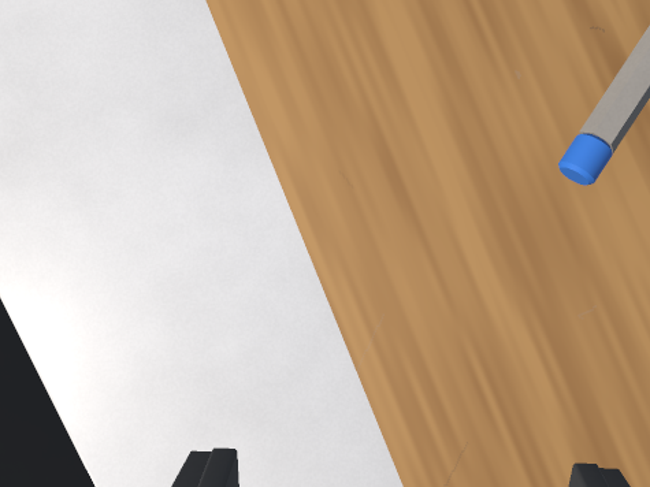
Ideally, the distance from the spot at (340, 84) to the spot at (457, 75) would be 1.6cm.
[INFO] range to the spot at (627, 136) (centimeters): 14.3
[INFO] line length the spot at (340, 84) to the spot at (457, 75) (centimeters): 3.1
